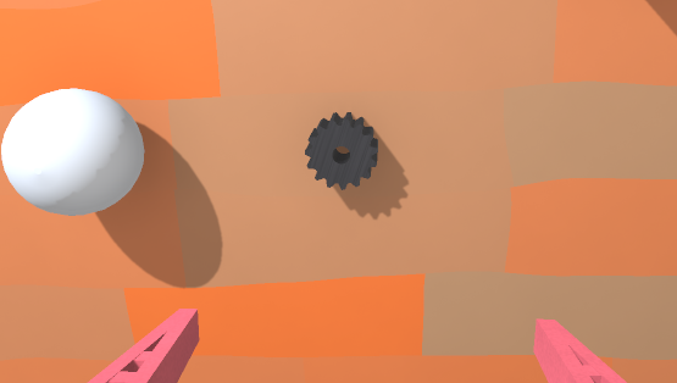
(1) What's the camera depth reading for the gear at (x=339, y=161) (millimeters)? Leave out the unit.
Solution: 296
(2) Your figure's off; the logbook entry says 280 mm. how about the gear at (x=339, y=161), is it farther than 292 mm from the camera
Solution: No.
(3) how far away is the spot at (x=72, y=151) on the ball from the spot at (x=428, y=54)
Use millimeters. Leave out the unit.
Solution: 176
